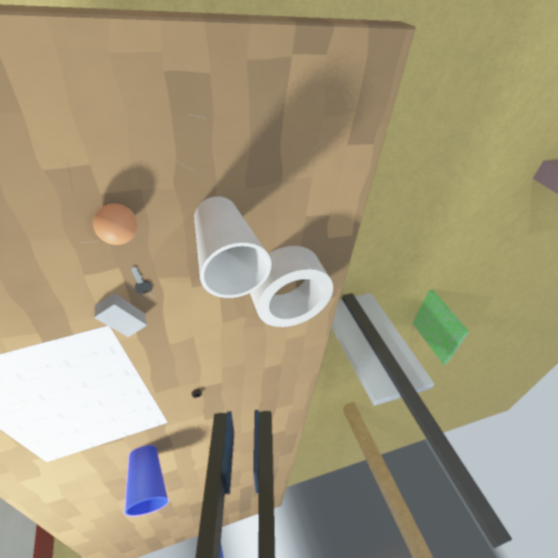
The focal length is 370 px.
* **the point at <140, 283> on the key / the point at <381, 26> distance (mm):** 368
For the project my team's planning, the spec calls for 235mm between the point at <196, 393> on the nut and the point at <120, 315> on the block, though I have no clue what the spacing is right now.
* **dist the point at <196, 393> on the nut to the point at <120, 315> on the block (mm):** 253
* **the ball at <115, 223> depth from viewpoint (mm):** 344
